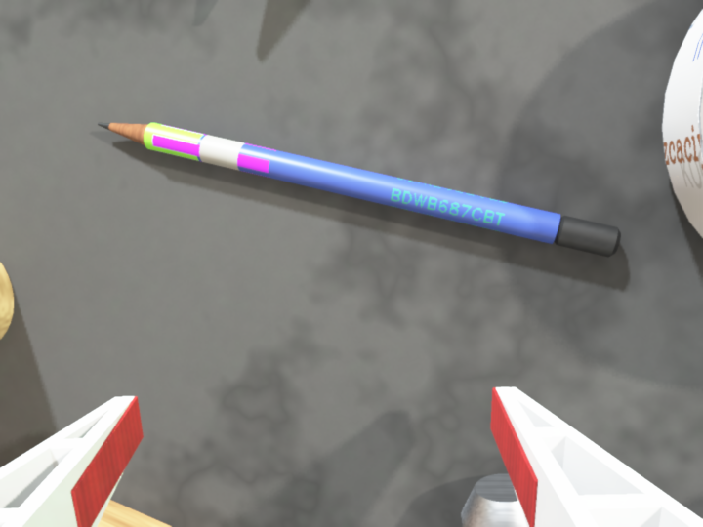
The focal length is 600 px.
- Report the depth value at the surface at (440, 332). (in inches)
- It's about 6.2 inches away.
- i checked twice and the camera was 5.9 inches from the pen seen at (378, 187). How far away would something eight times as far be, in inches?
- That comes to 47.2 inches.
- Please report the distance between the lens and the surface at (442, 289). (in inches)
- The depth is 6.2 inches.
